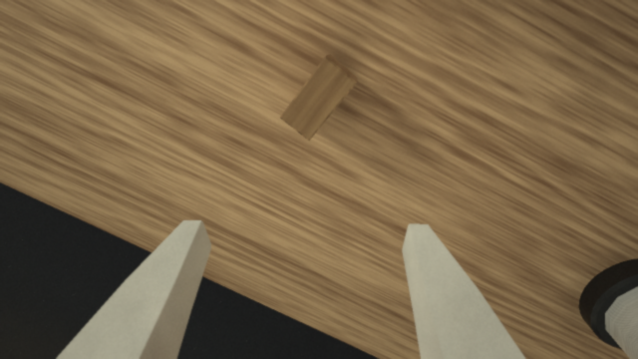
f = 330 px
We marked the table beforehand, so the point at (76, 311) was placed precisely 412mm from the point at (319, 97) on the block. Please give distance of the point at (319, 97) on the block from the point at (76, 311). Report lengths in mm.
412mm

